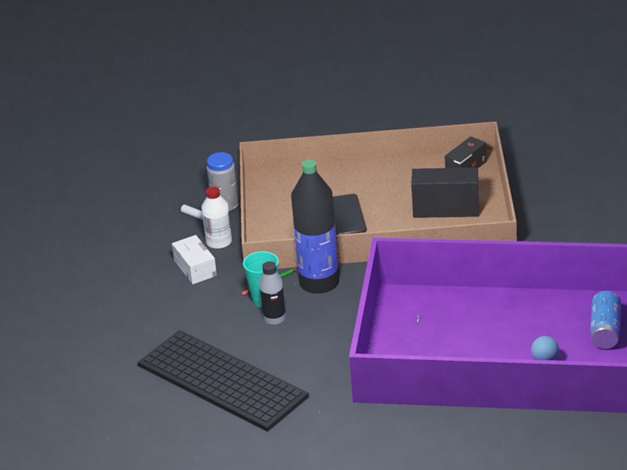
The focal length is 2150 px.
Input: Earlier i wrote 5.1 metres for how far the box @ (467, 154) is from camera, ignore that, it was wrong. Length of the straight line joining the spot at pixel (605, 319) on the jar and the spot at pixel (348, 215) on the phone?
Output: Around 0.72 metres.
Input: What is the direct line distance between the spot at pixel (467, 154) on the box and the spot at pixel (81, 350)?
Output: Around 1.02 metres.
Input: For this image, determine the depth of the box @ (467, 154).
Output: Around 4.93 metres.
